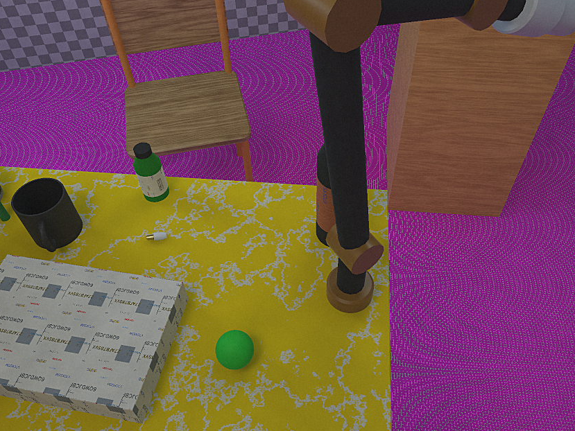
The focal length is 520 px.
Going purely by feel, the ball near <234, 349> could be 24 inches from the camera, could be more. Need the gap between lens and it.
Approximately 29 inches
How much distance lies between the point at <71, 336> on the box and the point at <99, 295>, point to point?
Approximately 3 inches
